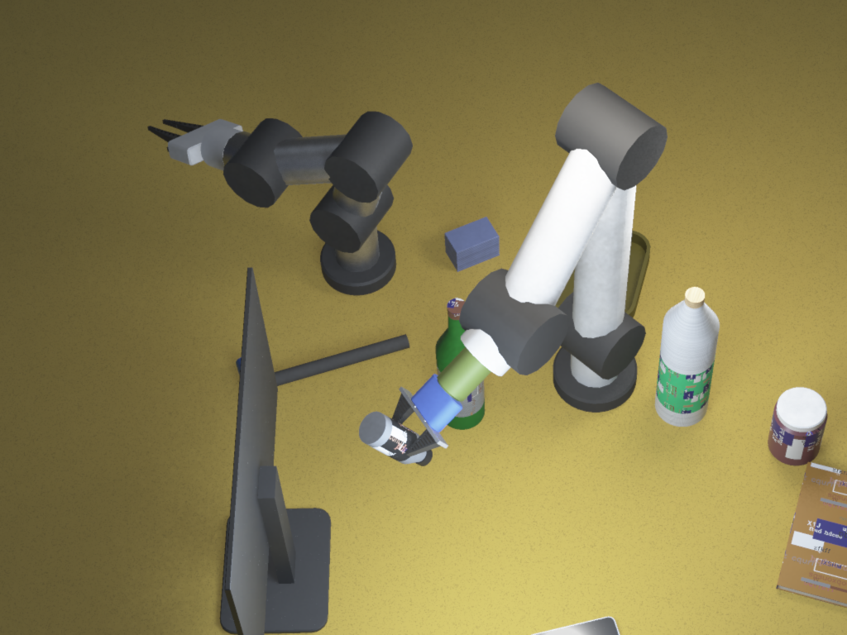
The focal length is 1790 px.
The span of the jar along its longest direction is 0.13 m.
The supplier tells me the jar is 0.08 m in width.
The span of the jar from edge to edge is 0.08 m.
